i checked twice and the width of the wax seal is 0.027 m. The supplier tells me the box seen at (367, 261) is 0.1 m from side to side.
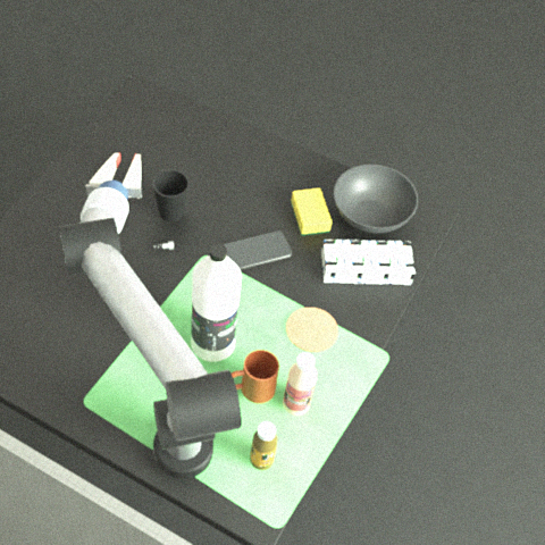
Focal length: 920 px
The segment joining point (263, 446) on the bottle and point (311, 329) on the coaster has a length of 0.4 m.
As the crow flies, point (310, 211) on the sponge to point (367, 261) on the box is 0.2 m.
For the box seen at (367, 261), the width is 0.1 m.
